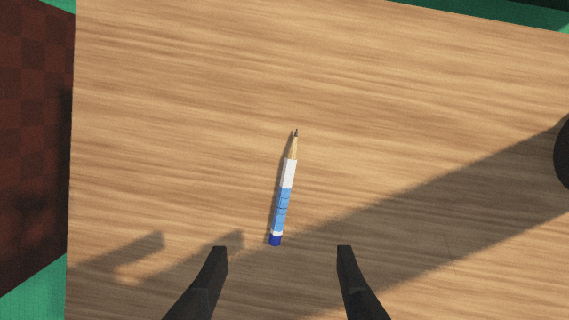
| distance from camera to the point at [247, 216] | 280 mm. |
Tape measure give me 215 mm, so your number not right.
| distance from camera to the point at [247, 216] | 215 mm. |
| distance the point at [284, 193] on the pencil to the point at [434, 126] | 107 mm. |
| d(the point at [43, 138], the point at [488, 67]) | 603 mm. |
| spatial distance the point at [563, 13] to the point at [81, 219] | 1096 mm. |
